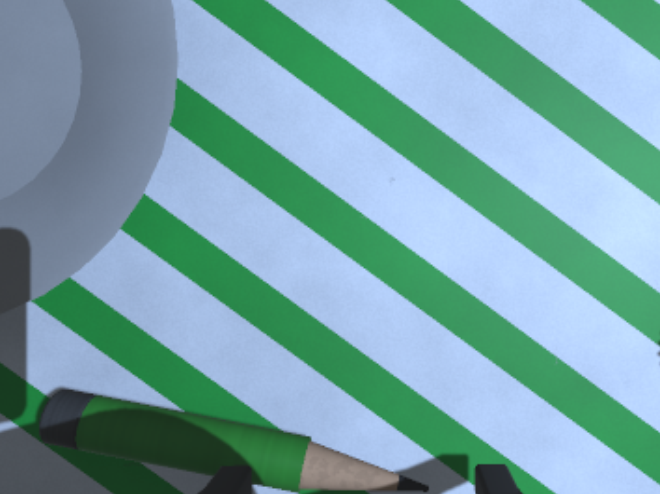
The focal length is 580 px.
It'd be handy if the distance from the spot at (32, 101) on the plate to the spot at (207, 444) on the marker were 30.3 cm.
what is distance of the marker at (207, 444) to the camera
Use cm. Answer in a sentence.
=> The marker at (207, 444) has a depth from the camera of 16.8 cm.
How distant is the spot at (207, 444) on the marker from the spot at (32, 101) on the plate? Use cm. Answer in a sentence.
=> The vector from the spot at (32, 101) on the plate to the spot at (207, 444) on the marker has a length of 11.4 cm.
